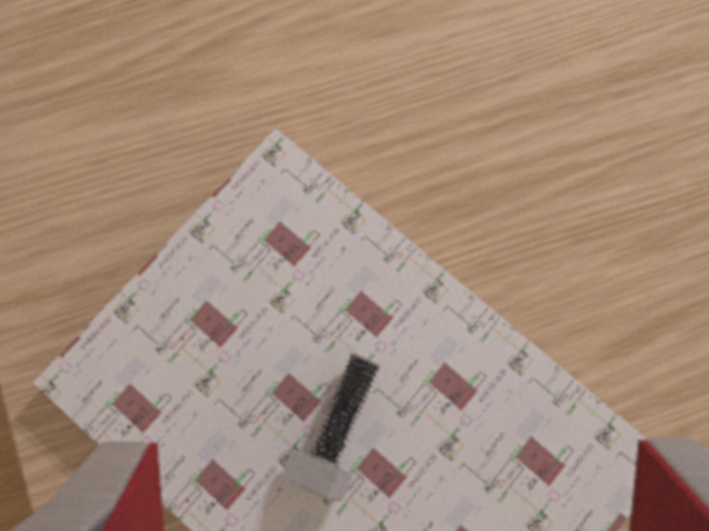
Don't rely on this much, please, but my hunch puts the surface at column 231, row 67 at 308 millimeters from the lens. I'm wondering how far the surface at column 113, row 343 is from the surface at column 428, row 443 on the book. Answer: ~153 millimeters
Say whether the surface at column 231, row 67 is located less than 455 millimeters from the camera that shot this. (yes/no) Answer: yes
